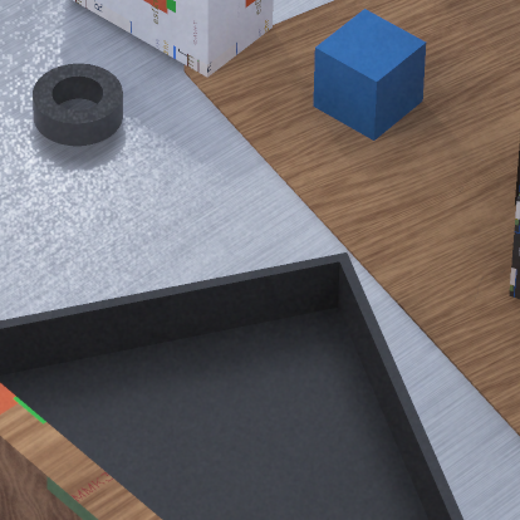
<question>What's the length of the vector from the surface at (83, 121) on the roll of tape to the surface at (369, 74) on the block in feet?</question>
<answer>0.6 feet</answer>
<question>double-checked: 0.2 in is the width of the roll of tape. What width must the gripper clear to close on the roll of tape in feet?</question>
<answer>Roughly 0.2 feet. The 0.2 in figure must have the wrong number or unit.</answer>
